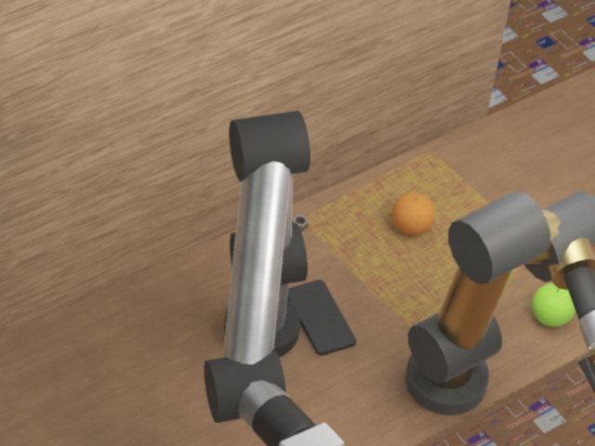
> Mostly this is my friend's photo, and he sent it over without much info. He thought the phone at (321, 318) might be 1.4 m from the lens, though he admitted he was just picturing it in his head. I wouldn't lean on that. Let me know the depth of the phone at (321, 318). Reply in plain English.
I'd estimate 3.07 m.
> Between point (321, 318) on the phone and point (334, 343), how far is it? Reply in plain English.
0.05 m
